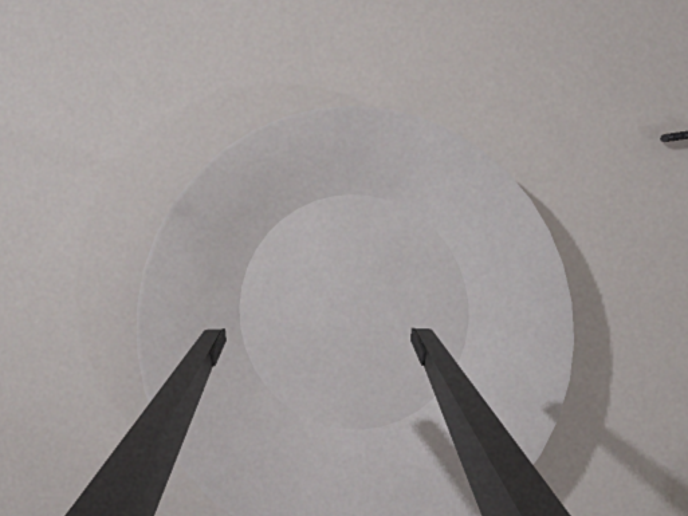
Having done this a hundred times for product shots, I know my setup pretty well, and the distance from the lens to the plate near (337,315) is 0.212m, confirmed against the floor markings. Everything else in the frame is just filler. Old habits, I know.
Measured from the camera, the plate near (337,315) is 0.212m away.
